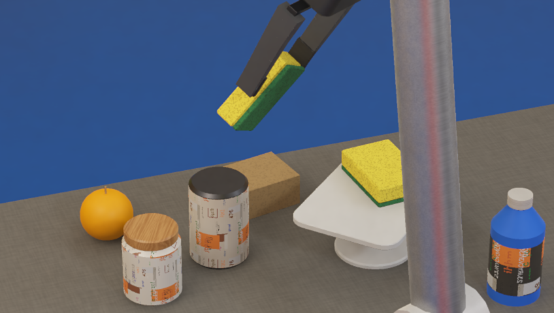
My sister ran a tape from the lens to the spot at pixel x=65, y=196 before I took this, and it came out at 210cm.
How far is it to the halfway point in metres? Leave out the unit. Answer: 1.05
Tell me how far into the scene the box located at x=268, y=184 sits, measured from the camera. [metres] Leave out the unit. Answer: 2.06
